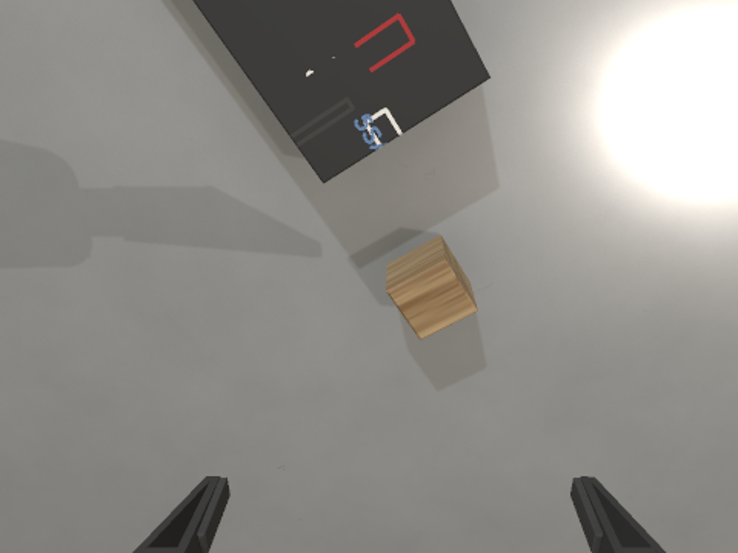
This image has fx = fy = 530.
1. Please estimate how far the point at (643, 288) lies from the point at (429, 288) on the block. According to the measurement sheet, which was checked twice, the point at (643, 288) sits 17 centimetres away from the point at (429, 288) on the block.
Straight line: 17 centimetres.
